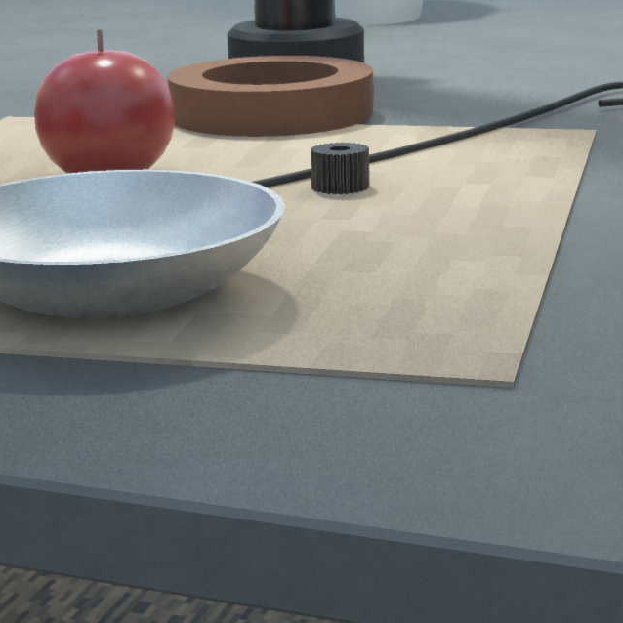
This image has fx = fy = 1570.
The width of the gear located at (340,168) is 0.026 metres.
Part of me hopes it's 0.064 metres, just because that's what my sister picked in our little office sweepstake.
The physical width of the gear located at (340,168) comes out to 0.026 metres.
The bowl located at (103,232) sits 0.613 metres from the camera.
